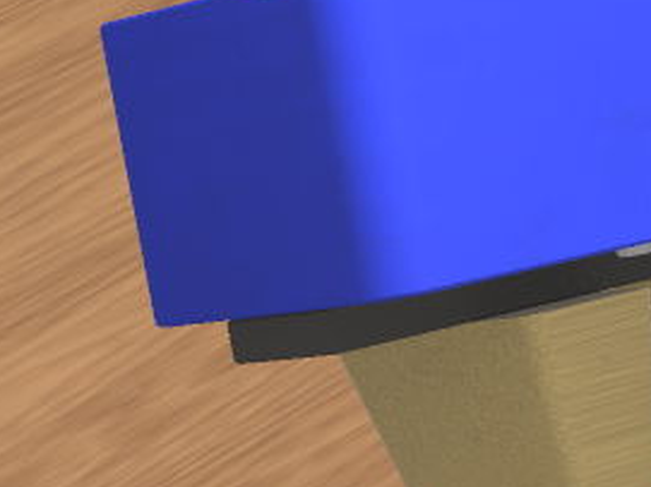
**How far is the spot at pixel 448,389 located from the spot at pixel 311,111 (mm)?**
50 mm

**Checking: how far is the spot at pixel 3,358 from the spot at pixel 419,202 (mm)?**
1263 mm

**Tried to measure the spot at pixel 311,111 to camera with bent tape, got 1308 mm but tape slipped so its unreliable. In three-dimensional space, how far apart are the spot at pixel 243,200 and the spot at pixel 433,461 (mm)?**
50 mm

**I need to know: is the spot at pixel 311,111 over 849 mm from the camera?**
no

